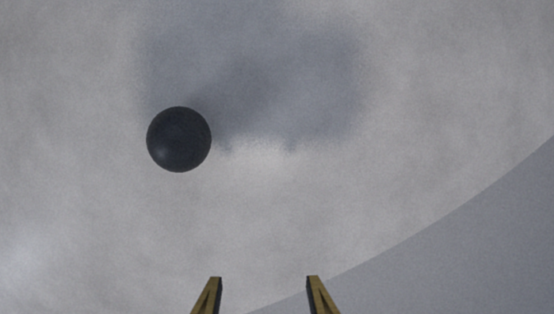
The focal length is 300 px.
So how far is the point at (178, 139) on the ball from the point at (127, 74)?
6.9 cm.
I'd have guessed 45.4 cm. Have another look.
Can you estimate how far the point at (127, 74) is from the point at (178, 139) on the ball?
6.9 cm.
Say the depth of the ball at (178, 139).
15.4 cm.
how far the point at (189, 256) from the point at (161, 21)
17.3 cm.
